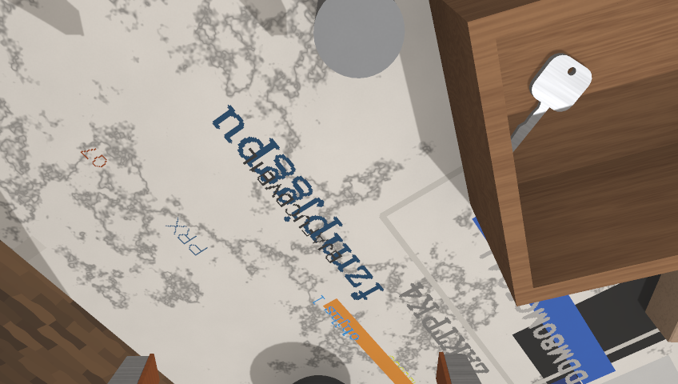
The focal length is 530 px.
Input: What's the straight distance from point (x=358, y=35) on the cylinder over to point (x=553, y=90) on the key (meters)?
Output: The direct distance between point (x=358, y=35) on the cylinder and point (x=553, y=90) on the key works out to 0.116 m.
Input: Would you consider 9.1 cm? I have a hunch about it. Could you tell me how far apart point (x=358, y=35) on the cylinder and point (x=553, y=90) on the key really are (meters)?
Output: From point (x=358, y=35) on the cylinder to point (x=553, y=90) on the key it is 0.116 m.
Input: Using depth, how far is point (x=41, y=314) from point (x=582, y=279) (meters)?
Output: A straight line from point (x=41, y=314) to point (x=582, y=279) would be 1.307 m long.
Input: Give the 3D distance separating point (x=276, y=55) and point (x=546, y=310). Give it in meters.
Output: Straight-line distance, point (x=276, y=55) to point (x=546, y=310): 0.227 m.
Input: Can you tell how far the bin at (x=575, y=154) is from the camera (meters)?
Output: Relative to the camera, the bin at (x=575, y=154) sits at a depth of 0.277 m.
